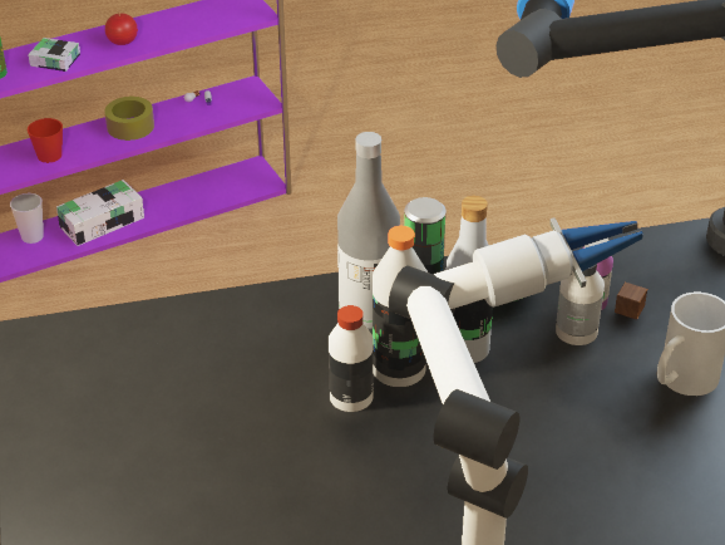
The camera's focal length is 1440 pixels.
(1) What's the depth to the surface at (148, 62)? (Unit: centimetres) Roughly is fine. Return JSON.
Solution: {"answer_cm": 401}
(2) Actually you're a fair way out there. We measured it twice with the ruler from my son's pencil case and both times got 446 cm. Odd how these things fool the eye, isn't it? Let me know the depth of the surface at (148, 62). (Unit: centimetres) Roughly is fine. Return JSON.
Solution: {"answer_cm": 446}
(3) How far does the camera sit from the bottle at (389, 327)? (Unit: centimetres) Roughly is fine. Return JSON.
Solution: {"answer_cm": 192}
